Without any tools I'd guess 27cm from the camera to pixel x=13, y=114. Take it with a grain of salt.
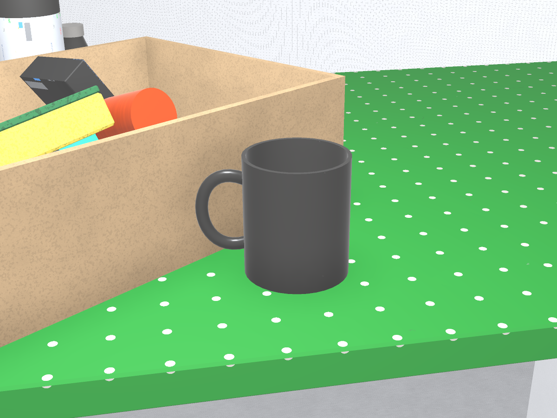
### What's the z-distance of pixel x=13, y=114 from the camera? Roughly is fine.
78cm

